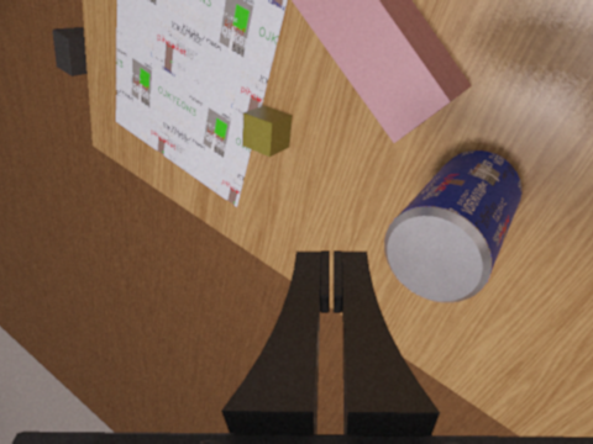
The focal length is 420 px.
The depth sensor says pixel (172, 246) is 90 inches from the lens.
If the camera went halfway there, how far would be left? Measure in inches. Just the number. 45
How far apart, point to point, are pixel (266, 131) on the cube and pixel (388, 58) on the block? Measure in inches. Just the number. 5.8
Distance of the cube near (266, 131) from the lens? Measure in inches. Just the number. 15.3
